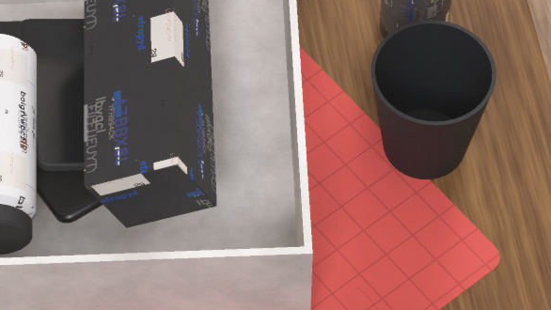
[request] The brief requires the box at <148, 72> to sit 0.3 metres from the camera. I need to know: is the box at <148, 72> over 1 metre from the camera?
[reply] Yes
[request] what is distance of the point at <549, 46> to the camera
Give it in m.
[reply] 2.4 metres
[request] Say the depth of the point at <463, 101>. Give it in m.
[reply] 1.6 metres
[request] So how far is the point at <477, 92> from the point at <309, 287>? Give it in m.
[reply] 0.2 metres
